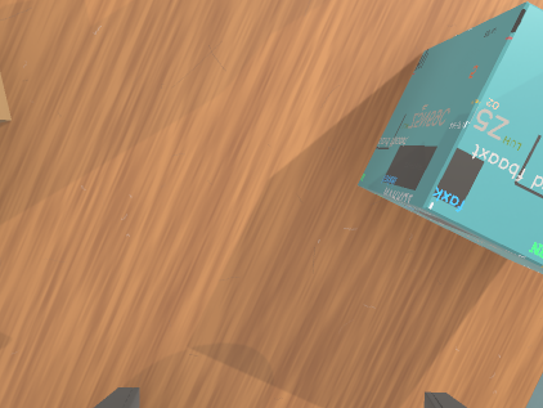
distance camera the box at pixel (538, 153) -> 5.5in.
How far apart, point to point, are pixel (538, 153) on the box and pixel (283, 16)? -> 4.6in.
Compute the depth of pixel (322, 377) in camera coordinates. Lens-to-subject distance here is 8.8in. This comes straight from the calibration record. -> 8.8in.
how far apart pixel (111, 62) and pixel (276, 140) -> 3.1in.
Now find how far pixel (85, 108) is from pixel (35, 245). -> 2.5in.
